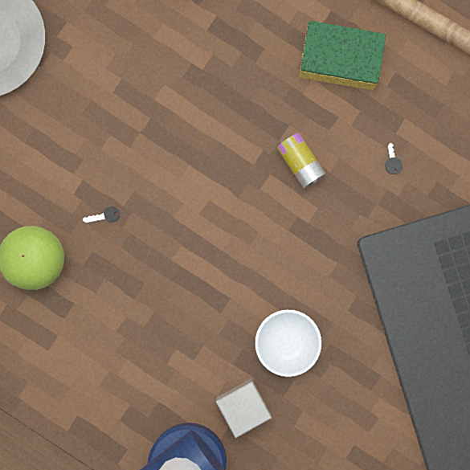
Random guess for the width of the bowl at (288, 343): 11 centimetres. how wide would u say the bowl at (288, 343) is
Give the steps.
Depth ~ 97.4 cm
Edge pixels: (255, 343), (320, 343)
Size in the image = 320 - 255 = 65 px
Focal length ~ 800 px
Actual size = depth * size in the image / focal length = 97.4 * 65 / 800 = 7.9 cm
